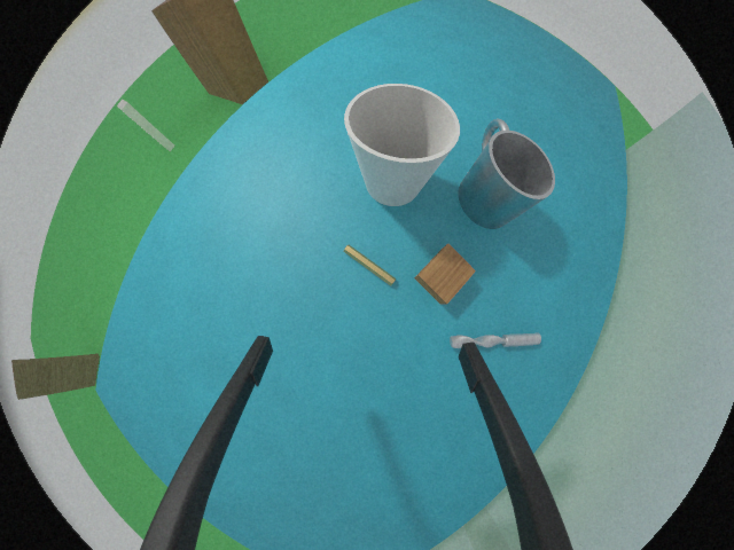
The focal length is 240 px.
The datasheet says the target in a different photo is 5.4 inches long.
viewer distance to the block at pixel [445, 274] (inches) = 7.8
